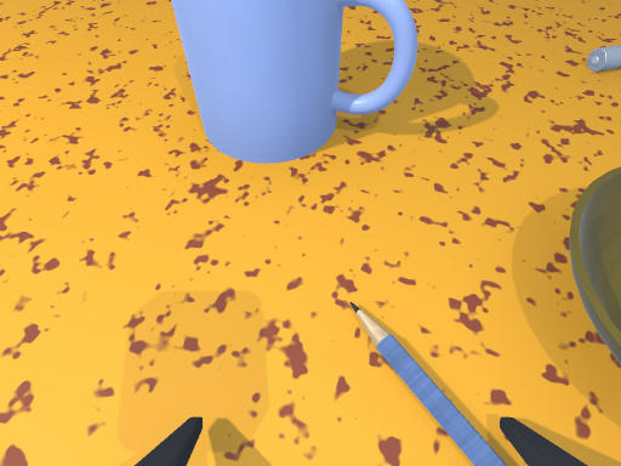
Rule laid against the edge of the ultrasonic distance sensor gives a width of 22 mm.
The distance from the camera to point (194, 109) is 238 mm.
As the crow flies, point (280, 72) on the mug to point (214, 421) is 139 mm.
